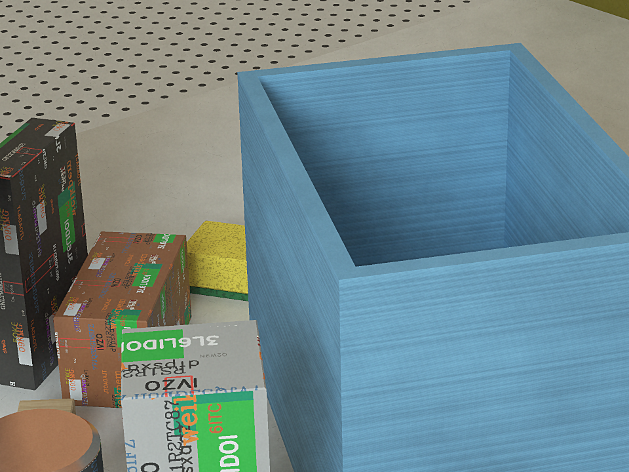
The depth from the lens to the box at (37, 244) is 114.8 cm.
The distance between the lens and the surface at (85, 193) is 146.1 cm.
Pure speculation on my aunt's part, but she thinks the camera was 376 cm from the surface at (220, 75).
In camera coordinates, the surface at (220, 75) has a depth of 404.1 cm.
